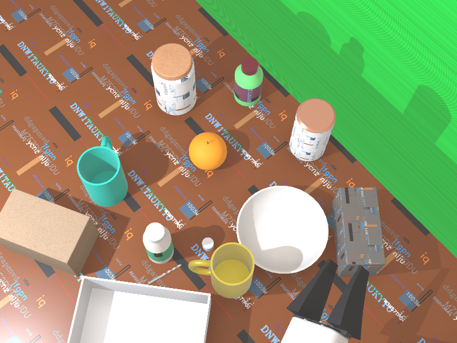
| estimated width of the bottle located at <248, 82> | 5 cm |
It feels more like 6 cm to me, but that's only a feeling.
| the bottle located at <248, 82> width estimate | 5 cm |
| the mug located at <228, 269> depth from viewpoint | 107 cm |
